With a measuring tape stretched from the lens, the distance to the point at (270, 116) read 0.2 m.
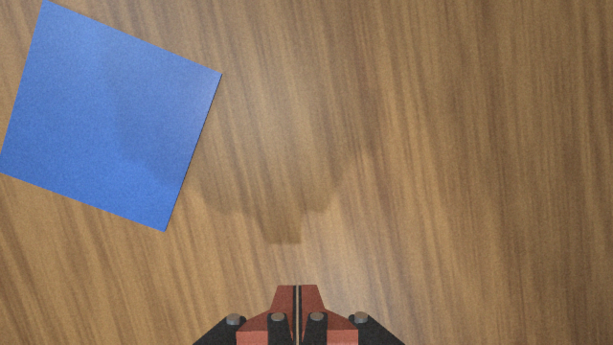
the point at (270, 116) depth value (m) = 0.2
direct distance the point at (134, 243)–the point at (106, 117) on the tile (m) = 0.074
